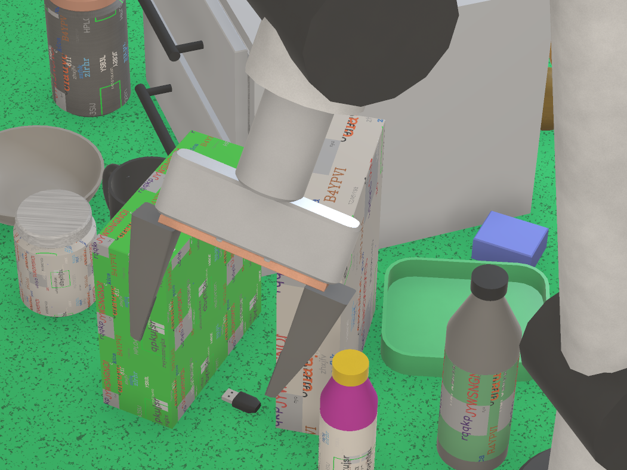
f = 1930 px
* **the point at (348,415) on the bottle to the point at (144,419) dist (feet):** 0.7
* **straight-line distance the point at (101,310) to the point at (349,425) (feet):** 0.8
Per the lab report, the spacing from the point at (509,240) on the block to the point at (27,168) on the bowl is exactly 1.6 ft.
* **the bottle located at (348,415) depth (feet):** 5.1
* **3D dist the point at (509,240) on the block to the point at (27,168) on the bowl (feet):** 1.6
